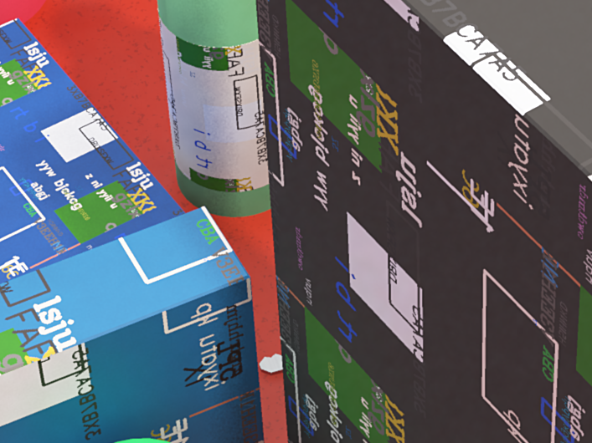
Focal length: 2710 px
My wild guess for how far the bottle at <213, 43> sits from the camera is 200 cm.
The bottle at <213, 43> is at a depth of 102.8 cm.
